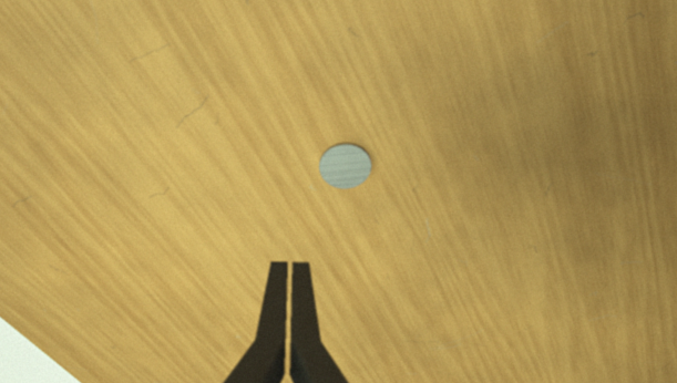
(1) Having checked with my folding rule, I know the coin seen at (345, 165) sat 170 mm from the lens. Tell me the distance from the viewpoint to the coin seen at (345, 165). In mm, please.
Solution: That's given as 170 mm.
